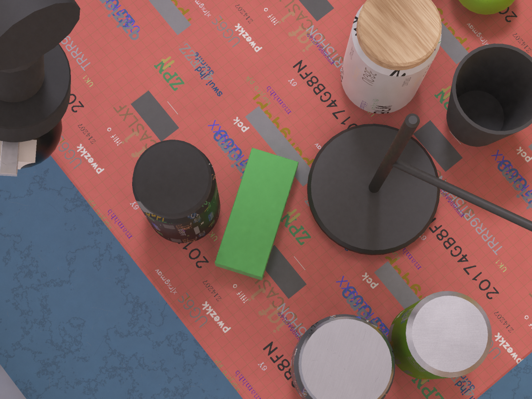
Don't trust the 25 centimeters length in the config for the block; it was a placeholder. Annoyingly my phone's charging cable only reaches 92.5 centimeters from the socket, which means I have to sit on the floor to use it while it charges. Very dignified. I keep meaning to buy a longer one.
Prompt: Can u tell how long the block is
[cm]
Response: 10.9

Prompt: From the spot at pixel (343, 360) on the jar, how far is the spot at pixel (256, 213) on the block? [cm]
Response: 16.7

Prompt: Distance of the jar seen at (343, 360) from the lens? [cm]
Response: 81.4

